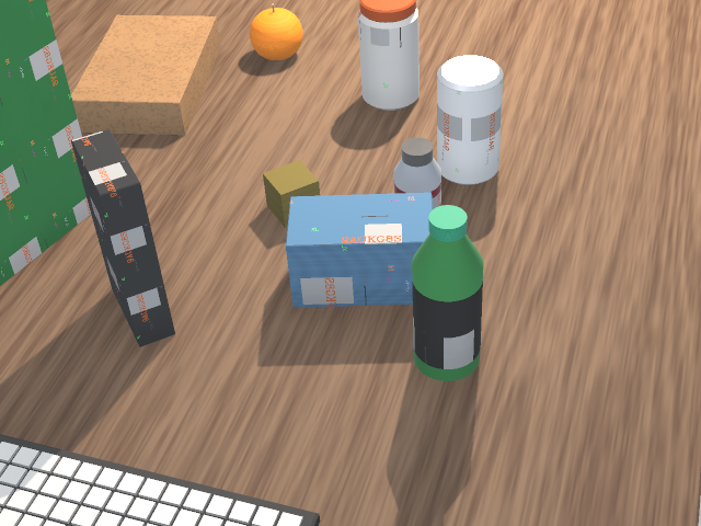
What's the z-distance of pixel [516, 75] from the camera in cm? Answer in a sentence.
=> Pixel [516, 75] sits 128.3 cm from the camera.
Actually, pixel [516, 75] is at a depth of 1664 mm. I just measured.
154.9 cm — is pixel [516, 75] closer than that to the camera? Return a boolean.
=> false
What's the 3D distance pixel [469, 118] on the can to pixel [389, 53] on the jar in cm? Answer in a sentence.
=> The straight-line distance between pixel [469, 118] on the can and pixel [389, 53] on the jar is 21.2 cm.
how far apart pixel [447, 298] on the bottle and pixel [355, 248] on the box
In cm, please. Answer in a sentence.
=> A straight line from pixel [447, 298] on the bottle to pixel [355, 248] on the box would be 16.3 cm long.
